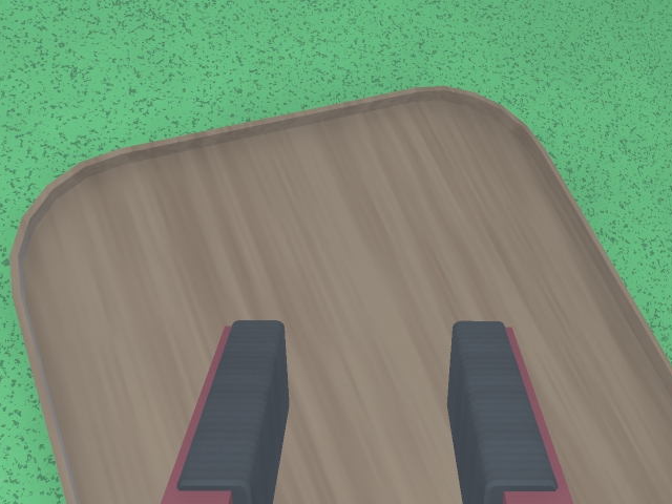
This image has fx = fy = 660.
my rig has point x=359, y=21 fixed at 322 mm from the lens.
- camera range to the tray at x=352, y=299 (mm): 255
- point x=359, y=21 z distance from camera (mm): 322
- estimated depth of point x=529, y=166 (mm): 301
